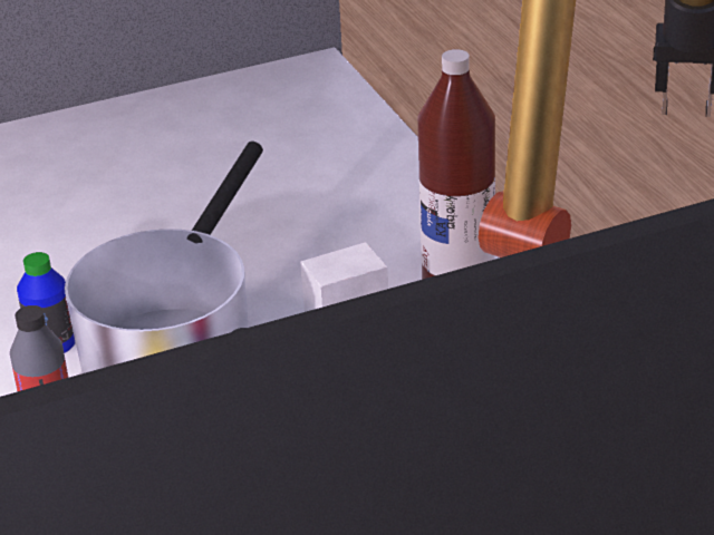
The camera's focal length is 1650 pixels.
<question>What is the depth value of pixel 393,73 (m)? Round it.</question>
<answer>About 4.4 metres from the camera.</answer>
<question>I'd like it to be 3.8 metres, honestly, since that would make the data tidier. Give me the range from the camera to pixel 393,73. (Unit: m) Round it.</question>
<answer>Its depth is about 4.4 metres.</answer>
